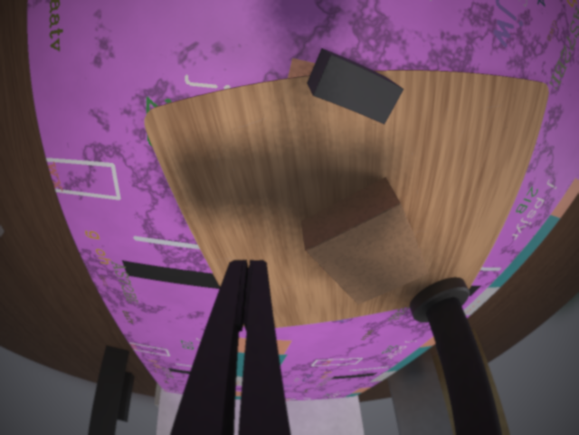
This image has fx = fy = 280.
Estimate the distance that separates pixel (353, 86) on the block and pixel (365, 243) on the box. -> Close to 120 millimeters.
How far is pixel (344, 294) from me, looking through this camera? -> Roughly 321 millimeters.
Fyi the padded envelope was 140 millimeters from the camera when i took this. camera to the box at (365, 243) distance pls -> Depth: 210 millimeters.
